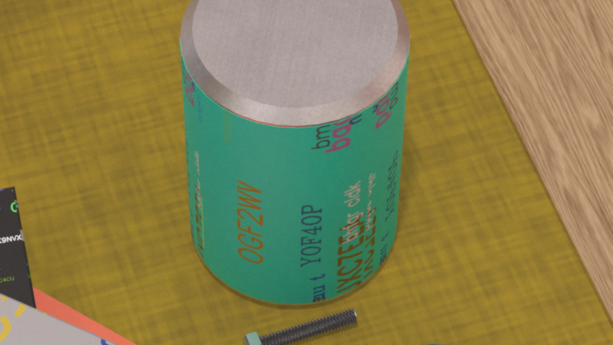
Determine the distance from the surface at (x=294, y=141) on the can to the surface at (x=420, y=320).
10.8 centimetres

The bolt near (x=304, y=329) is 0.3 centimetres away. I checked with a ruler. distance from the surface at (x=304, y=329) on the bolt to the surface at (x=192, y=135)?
8.2 centimetres

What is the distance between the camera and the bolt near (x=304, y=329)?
About 76.2 centimetres, going by the photo. Is 0.3 centimetres a typo?

